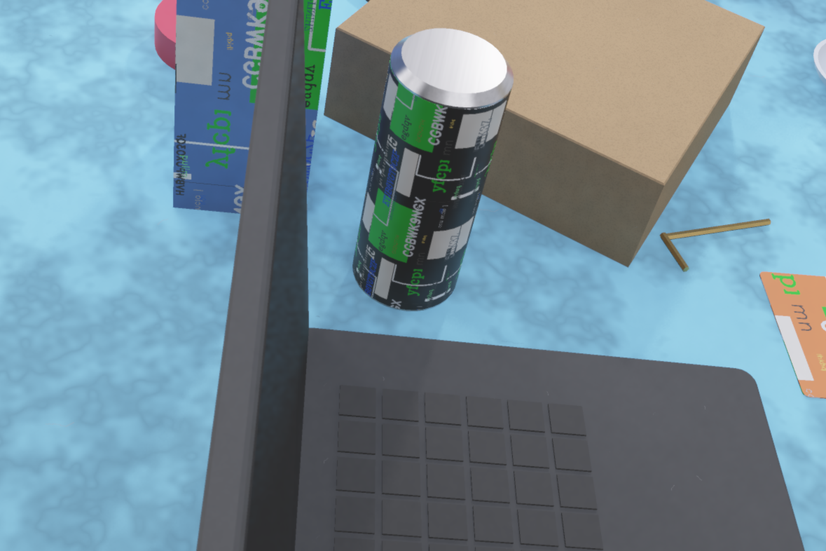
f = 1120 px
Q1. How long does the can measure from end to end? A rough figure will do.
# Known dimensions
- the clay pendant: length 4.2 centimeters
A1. 14 centimeters

